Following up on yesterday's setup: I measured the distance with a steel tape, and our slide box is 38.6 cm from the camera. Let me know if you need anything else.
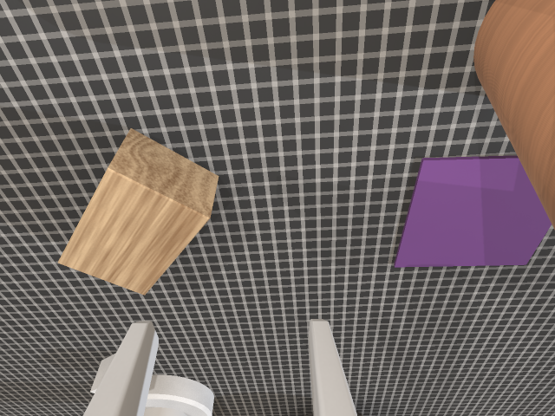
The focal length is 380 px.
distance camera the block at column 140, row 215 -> 16.6 cm.
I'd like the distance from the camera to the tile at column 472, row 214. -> 20.5 cm.
